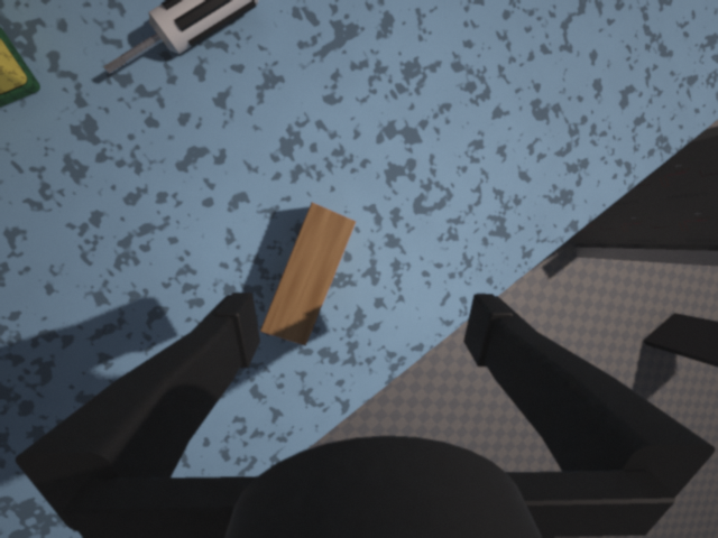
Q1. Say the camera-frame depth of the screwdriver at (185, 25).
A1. 134 mm

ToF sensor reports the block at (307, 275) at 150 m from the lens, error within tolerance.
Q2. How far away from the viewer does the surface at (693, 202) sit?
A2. 767 mm

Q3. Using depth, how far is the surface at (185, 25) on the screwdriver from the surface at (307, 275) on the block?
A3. 136 mm

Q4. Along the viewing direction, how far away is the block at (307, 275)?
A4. 150 m can't be right. It looks like about 152 mm.

